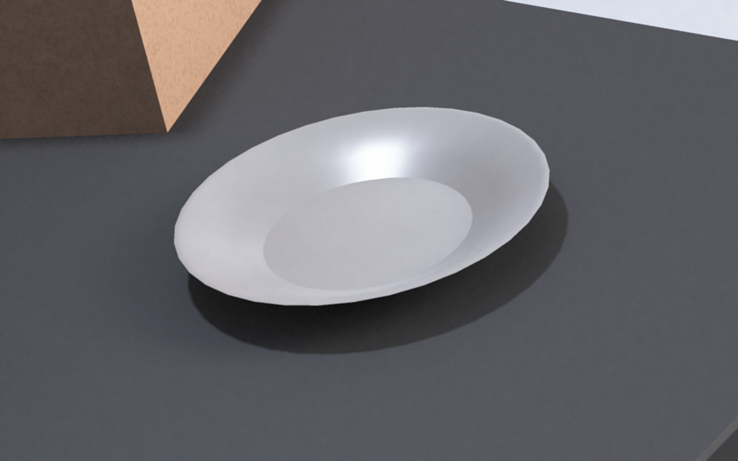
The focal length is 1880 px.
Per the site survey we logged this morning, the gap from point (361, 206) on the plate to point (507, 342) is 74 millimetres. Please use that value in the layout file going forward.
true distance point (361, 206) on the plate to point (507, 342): 74 millimetres.
